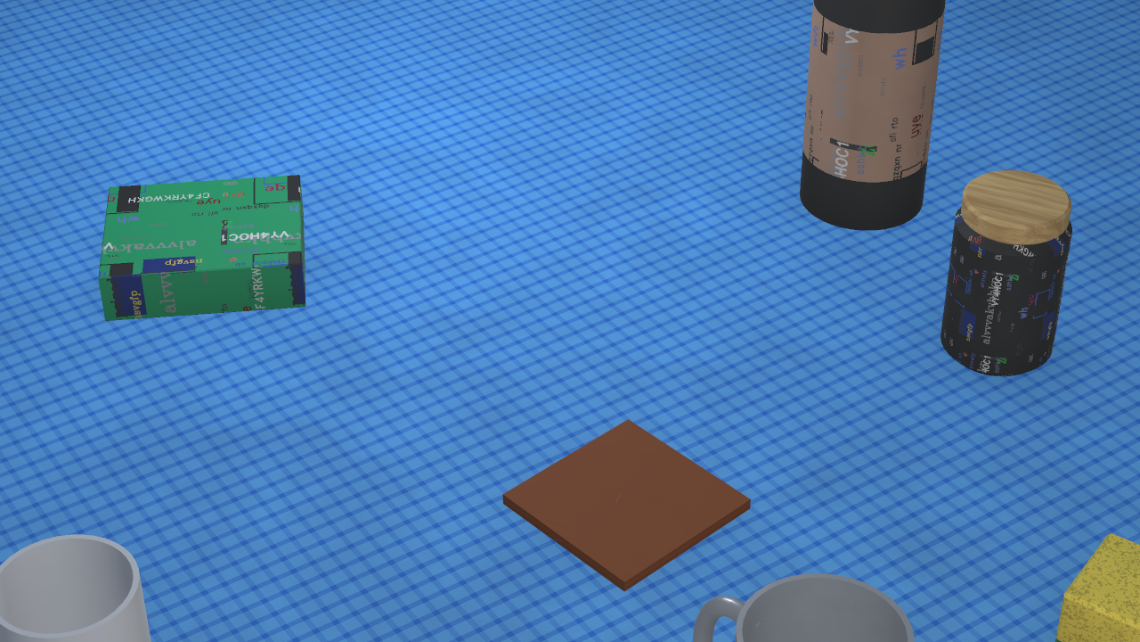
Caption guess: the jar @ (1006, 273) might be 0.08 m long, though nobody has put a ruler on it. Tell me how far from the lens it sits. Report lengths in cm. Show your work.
True size ≈ 12.9 cm
Endpoints: (994, 376), (1020, 171)
Size in pixels = √((1020 − 994)² + (376 − 171)²) = 207 px
Focal length ≈ 2080 px
Distance = focal length × true size / size in pixels = 2080 × 12.9 / 207 = 129.6 cm
